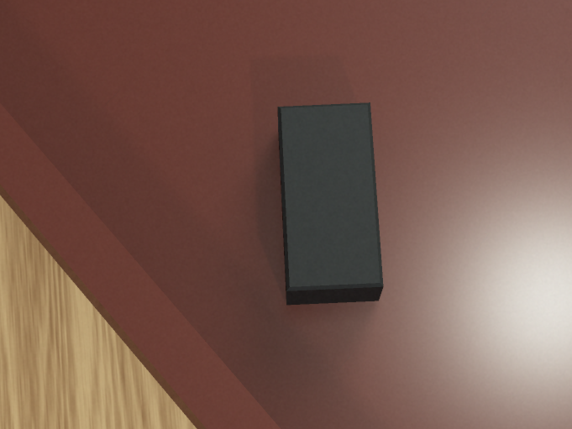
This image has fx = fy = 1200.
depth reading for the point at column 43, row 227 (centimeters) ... 29
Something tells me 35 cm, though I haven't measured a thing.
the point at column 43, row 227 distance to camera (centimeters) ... 29
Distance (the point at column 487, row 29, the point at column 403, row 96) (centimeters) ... 4
